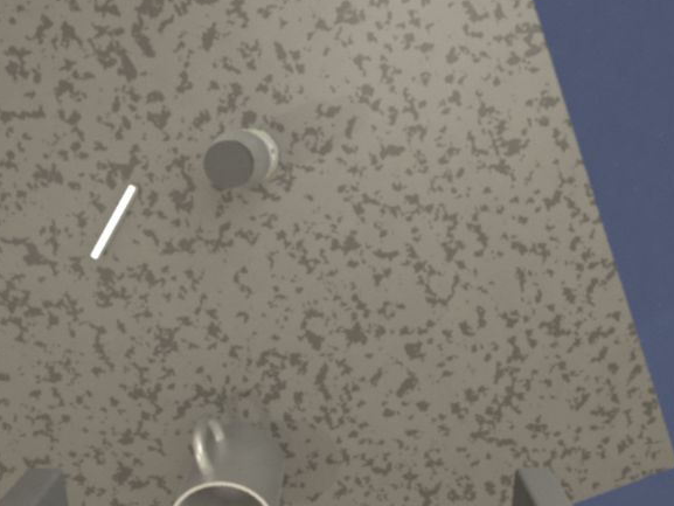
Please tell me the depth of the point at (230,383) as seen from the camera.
Roughly 51.2 cm.
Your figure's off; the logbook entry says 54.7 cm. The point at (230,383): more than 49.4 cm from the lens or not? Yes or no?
yes
